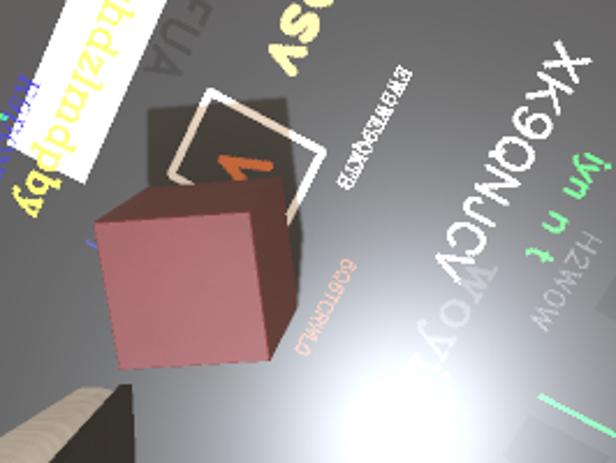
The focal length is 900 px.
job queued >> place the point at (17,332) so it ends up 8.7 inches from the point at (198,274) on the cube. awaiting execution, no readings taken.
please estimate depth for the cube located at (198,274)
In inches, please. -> 9.3 inches
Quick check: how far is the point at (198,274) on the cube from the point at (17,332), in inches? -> 3.5 inches
